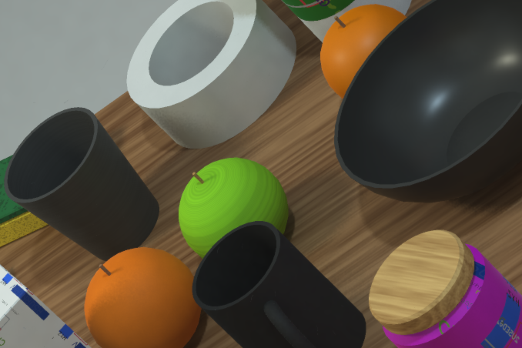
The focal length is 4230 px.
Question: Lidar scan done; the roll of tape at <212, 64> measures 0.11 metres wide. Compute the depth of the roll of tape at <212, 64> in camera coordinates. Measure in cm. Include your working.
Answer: Real size ~ 11.0 cm (your figure)
Edges: (154, 121), (268, 7)
Size in the image = sqrt((268 - 154)**2 + (121 - 7)**2) = 161 px
Distance from the camera = focal length * real size / size in the image = 4230 * 11.0 / 161 = 289.0 cm
